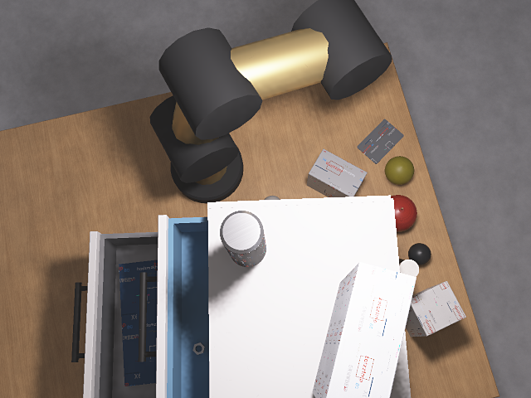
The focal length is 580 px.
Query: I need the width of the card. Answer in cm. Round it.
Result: ~5 cm
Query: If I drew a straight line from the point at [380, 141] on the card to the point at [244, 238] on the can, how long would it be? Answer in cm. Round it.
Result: ~58 cm
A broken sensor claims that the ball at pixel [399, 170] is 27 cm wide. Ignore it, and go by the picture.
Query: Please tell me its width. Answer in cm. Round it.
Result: ~5 cm
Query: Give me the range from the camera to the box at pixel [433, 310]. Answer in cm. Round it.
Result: ~97 cm
